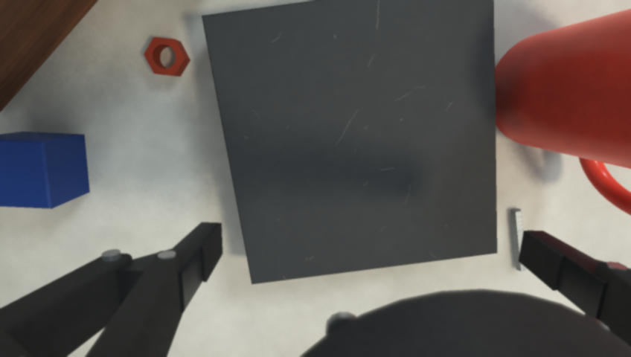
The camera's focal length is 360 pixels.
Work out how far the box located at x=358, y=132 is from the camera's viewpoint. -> 7.1 inches.
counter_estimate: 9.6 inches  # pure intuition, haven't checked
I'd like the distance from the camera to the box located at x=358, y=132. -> 7.1 inches.
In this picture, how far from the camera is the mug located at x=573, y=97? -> 5.7 inches.
